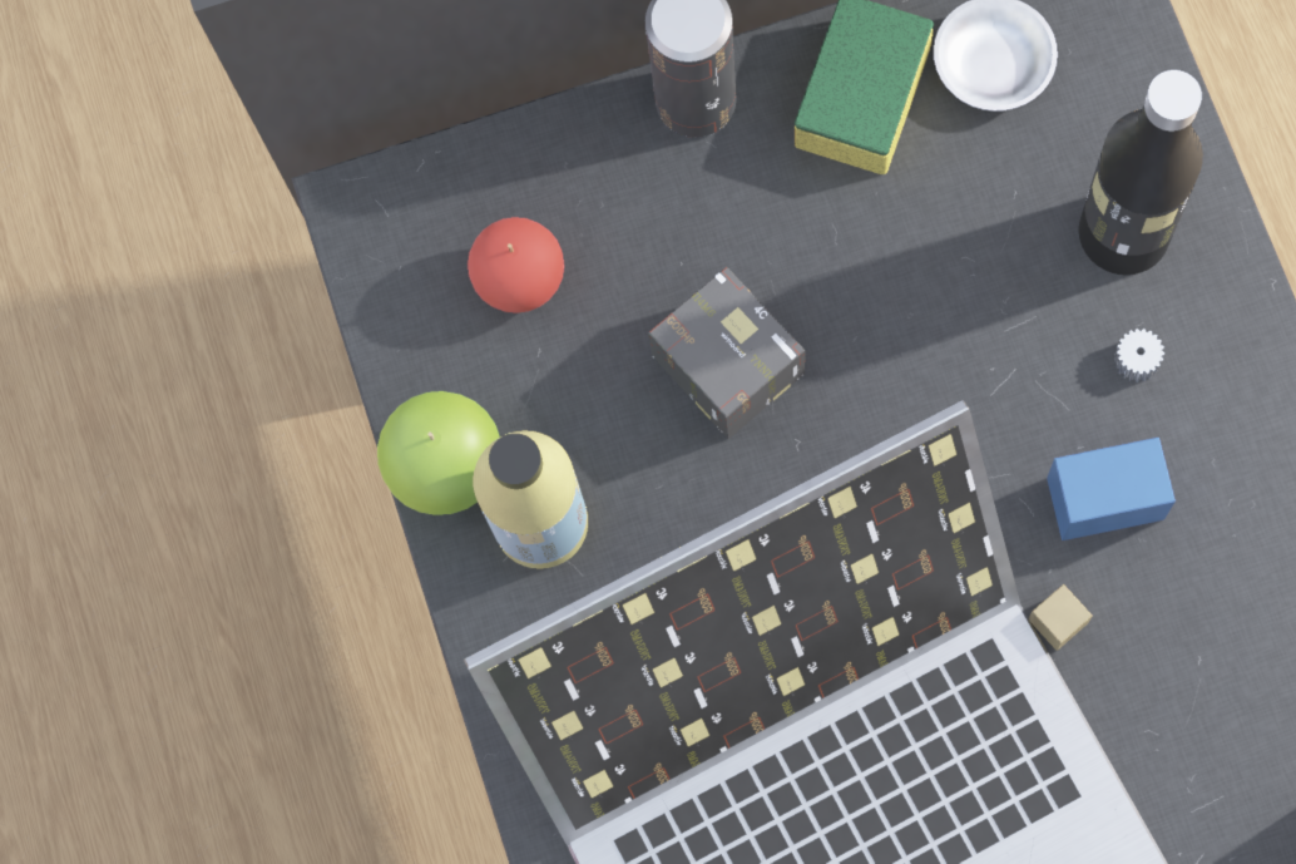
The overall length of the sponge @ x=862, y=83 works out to 0.1 m.
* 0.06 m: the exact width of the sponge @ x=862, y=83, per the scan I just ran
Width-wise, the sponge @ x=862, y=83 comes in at 0.06 m.
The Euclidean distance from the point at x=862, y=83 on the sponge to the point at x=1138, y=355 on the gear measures 0.23 m.
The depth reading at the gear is 1.51 m.
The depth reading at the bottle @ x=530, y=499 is 1.38 m.
